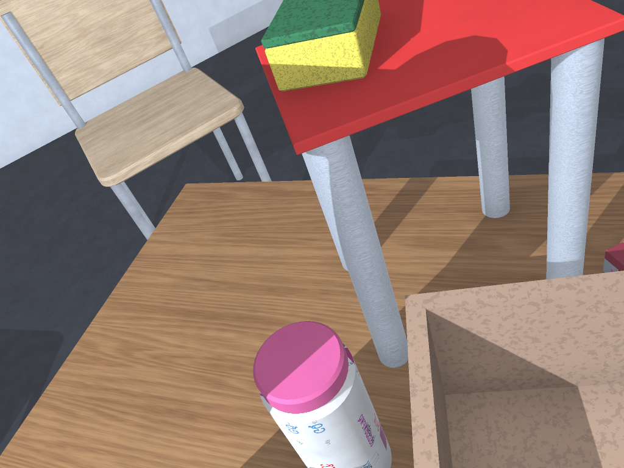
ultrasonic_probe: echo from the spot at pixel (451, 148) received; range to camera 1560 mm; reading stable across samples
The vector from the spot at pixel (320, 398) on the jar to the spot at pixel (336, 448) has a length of 47 mm.
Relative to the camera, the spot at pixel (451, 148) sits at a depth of 1560 mm.
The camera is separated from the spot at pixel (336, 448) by 292 mm.
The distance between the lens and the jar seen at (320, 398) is 263 mm.
